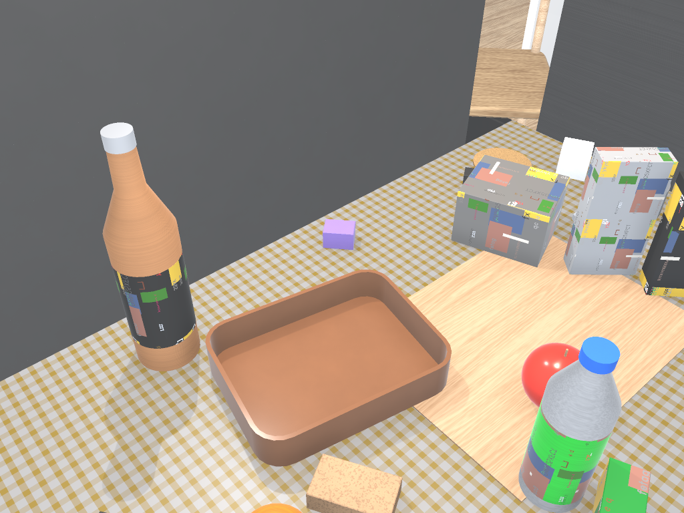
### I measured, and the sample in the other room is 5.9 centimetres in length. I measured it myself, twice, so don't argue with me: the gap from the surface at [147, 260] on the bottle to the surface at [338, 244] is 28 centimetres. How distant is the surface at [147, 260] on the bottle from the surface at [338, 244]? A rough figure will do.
28 centimetres.

